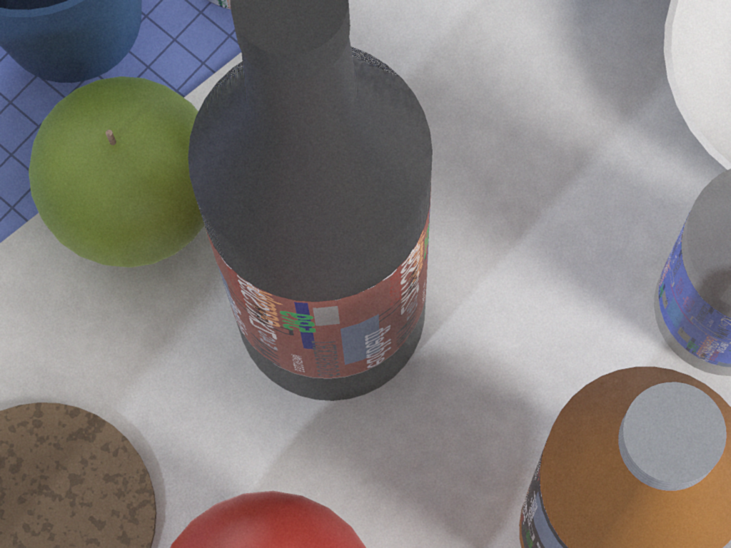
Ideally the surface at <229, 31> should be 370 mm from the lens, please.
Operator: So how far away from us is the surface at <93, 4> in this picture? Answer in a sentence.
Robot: The distance between the lens and the surface at <93, 4> is 719 mm.
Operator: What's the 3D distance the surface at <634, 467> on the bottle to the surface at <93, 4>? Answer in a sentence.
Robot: The distance from the surface at <634, 467> on the bottle to the surface at <93, 4> is 287 mm.
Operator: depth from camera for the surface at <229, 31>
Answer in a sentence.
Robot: Measured from the camera, the surface at <229, 31> is 810 mm away.
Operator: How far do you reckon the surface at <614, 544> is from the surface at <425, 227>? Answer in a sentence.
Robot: The vector from the surface at <614, 544> to the surface at <425, 227> has a length of 119 mm.
